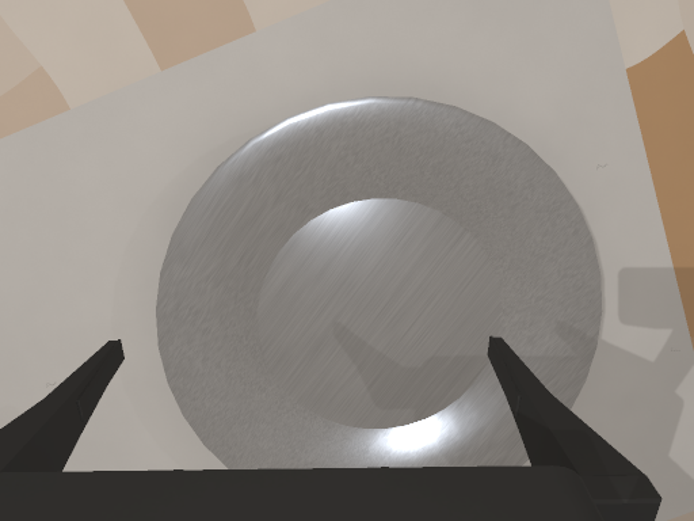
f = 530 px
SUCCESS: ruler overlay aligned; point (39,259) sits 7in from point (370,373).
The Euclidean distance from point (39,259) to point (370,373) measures 7in.
